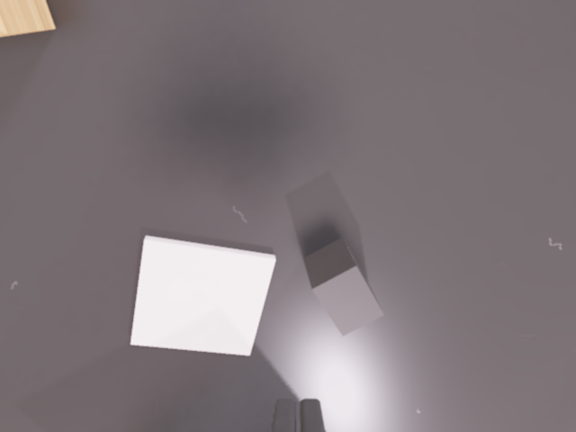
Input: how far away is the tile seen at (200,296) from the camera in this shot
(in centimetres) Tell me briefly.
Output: It's about 19 cm away.
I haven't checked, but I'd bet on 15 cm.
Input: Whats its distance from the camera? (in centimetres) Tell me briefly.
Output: It's about 19 cm away.
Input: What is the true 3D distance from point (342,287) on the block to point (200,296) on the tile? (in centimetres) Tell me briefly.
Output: Around 6.3 cm.
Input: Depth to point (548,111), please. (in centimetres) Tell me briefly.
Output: The depth is 17.5 cm.
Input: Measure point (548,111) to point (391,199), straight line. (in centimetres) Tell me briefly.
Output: That's roughly 7.4 cm.
